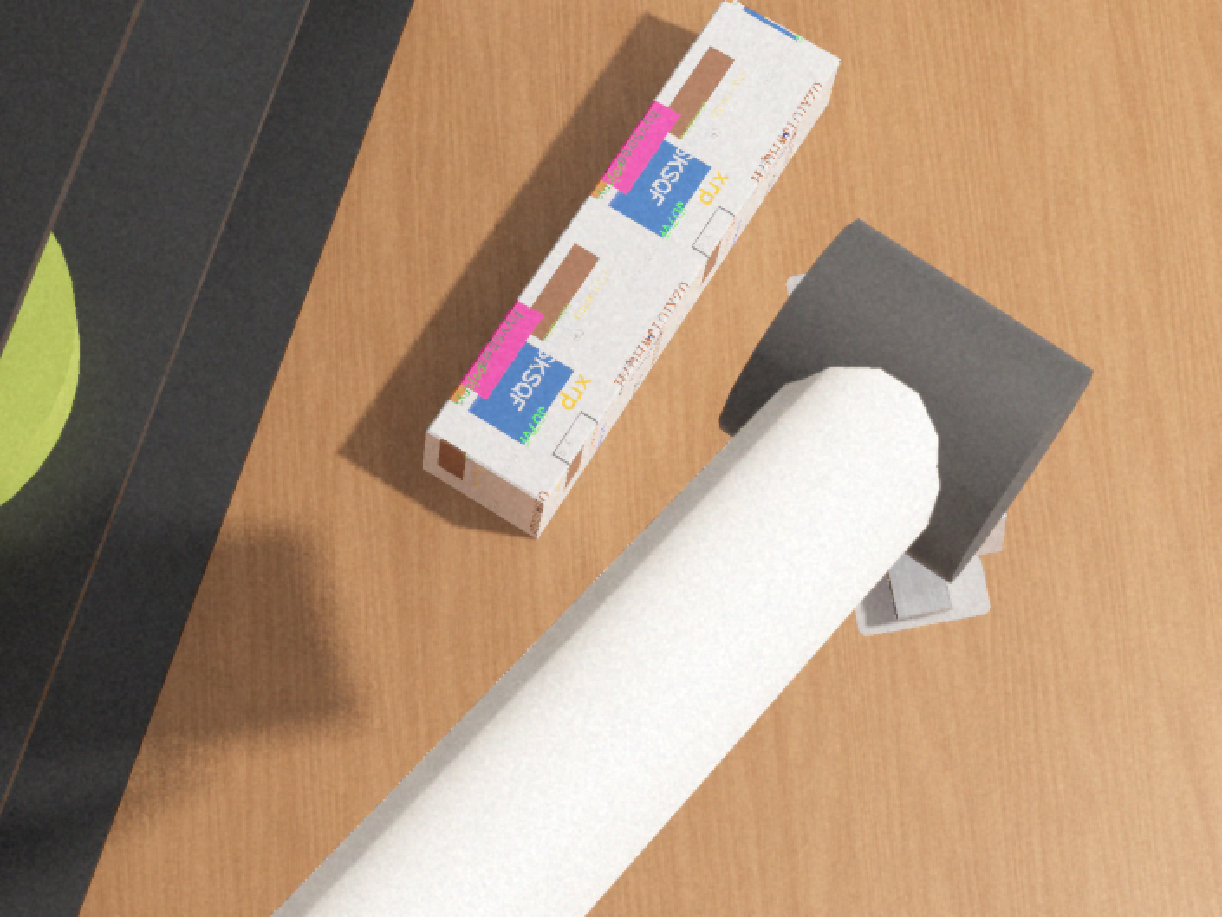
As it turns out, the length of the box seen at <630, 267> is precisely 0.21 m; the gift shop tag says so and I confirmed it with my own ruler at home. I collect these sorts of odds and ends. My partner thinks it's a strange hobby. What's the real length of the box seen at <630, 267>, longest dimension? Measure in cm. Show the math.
Physical size ≈ 21.0 cm (given)
Answer: 21.0 cm
